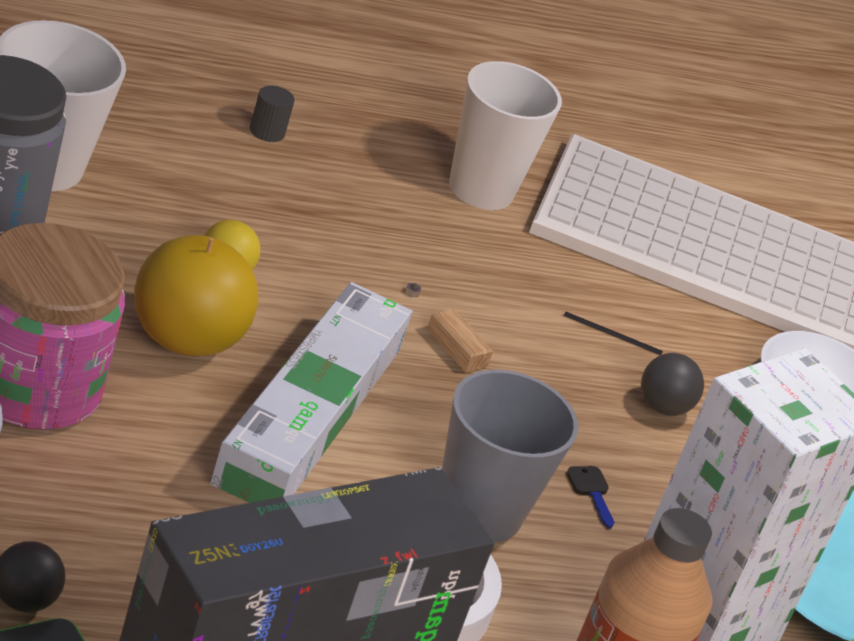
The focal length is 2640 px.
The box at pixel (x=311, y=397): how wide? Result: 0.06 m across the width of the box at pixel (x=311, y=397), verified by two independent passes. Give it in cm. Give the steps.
Actual span = 6.0 cm (as stated)
No estimate is needed, so the answer is 6.0 cm.
